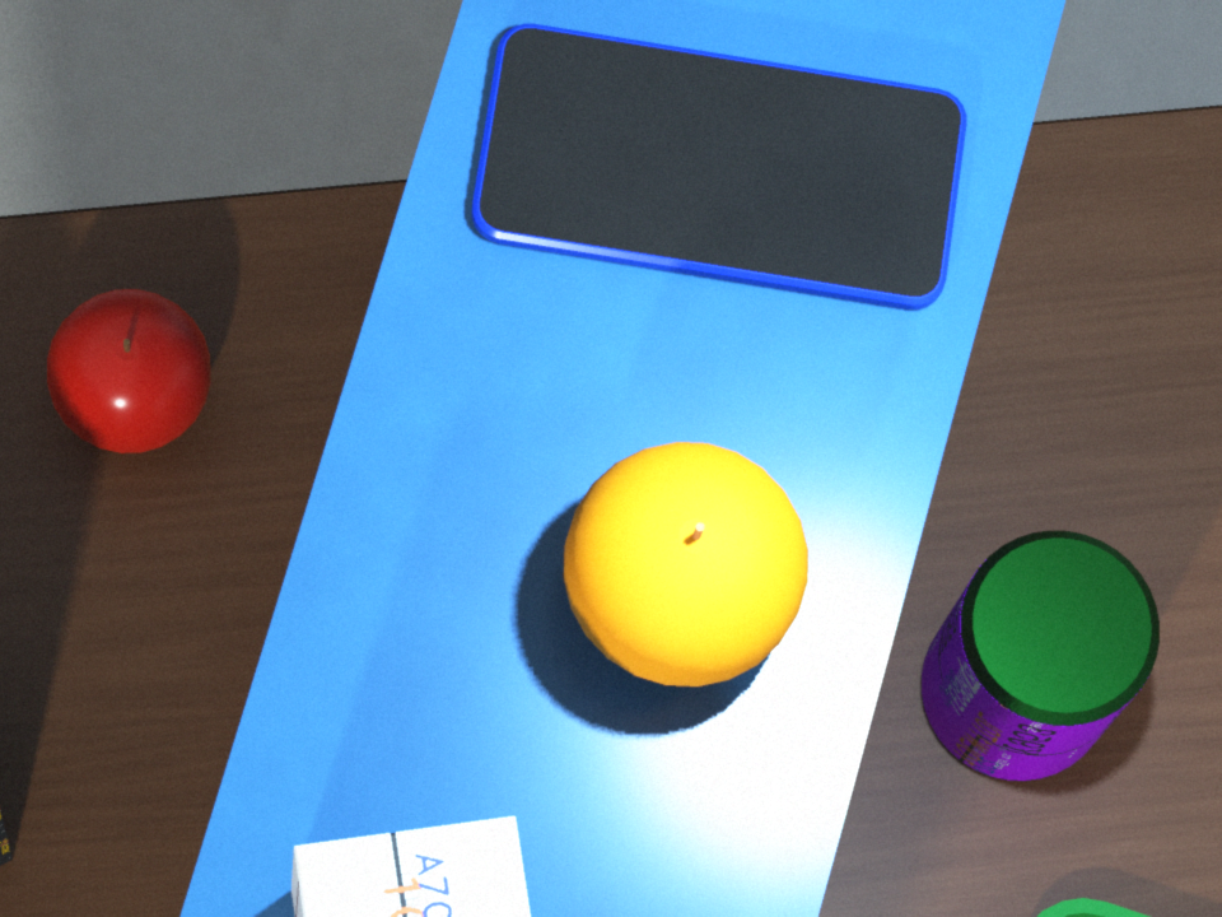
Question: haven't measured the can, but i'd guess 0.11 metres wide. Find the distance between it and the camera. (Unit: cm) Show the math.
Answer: Real size ≈ 7.2 cm
Endpoints: (963, 591), (1113, 719)
Size in pixels = √((1113 − 963)² + (719 − 591)²) = 197 px
Focal length ≈ 4630 px
Depth = focal length × real size / size in pixels = 4630 × 7.2 / 197 = 169.2 cm
